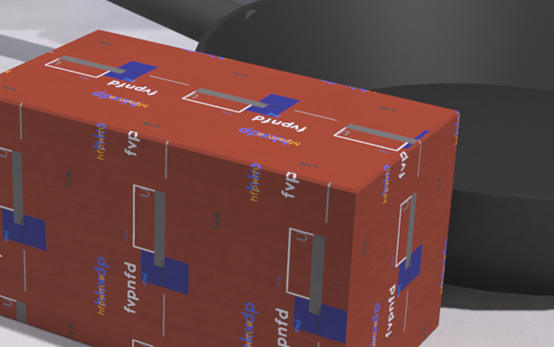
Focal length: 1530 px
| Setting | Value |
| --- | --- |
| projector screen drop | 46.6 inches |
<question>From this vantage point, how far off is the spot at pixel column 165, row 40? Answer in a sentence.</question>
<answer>It's roughly 28.5 inches from the lens.</answer>
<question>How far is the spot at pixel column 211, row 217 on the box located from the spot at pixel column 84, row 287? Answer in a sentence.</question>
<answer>My estimate is 2.2 inches.</answer>
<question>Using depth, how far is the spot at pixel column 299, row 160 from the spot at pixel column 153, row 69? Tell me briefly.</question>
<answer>Somewhere around 3.2 inches.</answer>
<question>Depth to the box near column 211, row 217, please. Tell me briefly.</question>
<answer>Around 16.6 inches.</answer>
